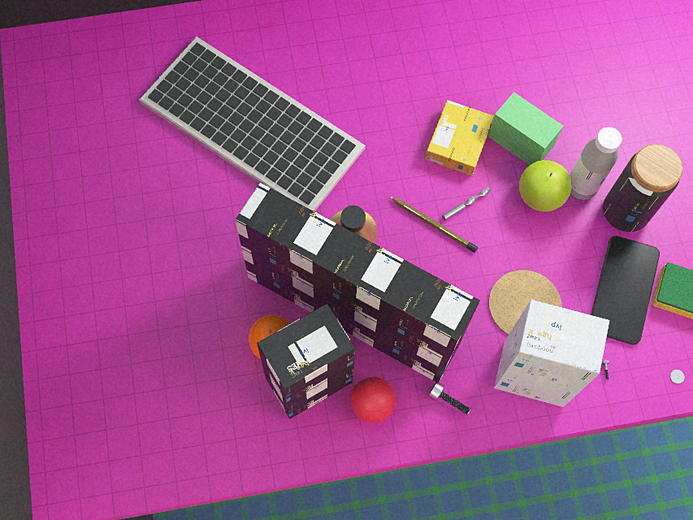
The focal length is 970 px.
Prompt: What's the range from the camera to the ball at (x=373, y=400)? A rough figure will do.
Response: 119 centimeters

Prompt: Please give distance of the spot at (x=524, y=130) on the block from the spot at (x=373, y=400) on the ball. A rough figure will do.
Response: 42 centimeters

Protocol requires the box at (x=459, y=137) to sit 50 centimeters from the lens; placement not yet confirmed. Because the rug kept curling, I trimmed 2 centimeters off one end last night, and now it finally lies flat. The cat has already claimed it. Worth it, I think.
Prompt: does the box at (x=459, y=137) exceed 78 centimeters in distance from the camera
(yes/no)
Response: yes

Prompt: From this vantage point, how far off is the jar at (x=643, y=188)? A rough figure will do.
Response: 122 centimeters

